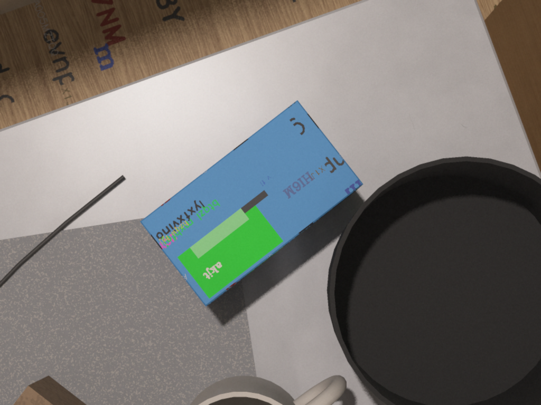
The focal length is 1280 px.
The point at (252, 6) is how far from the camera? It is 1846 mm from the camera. 1846 mm
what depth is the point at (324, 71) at 1047 mm
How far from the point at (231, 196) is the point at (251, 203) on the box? 16 mm
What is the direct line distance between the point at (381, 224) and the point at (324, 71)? 133 mm
